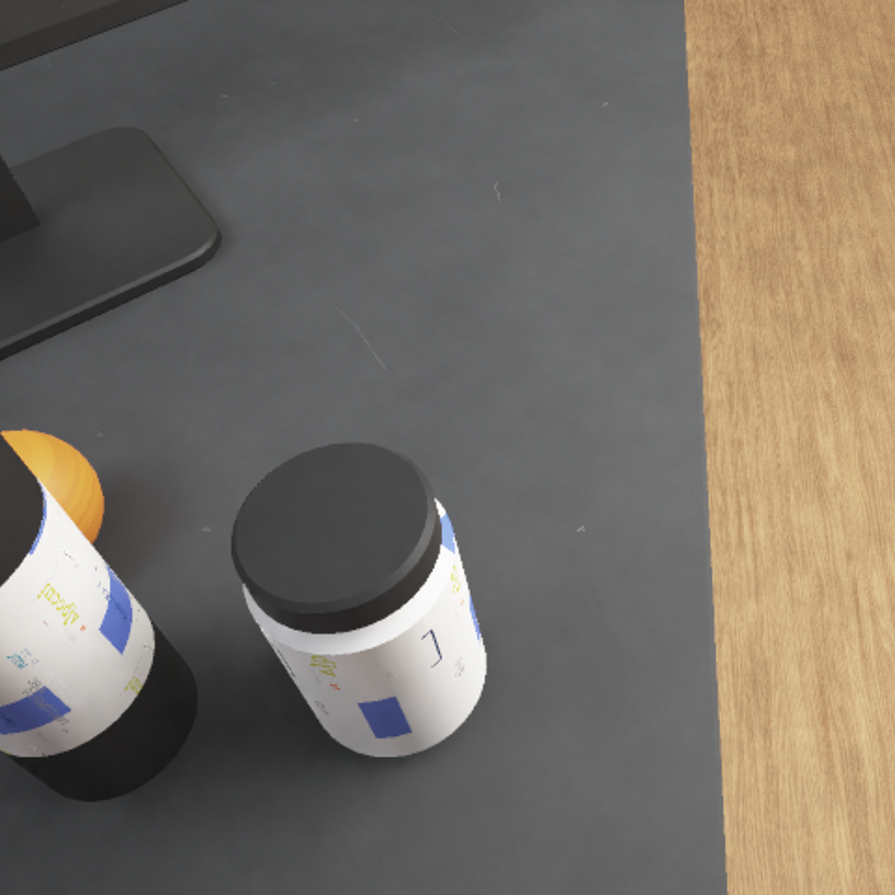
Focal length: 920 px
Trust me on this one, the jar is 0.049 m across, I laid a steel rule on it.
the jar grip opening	0.049 m
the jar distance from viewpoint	0.207 m
